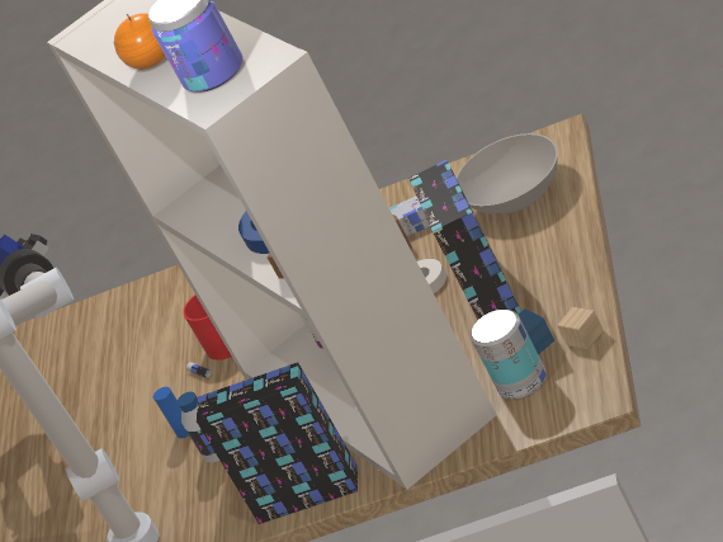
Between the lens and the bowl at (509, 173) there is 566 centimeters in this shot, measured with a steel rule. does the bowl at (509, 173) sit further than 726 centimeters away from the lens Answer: no
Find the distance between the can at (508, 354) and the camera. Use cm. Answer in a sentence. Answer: It's 501 centimeters away.
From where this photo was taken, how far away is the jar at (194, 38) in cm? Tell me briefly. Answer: 455 centimeters.
